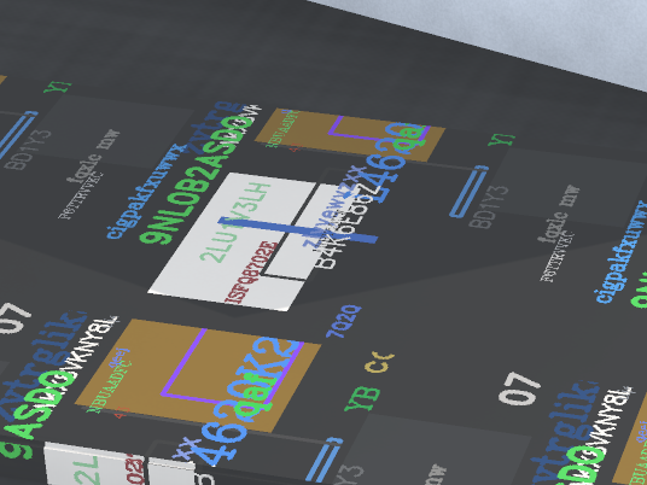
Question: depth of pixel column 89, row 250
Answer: Depth: 64.7 centimeters.

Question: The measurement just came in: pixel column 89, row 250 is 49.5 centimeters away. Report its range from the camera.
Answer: That's given as 49.5 centimeters.

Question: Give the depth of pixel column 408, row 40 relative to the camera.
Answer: The depth is 57.5 centimeters.

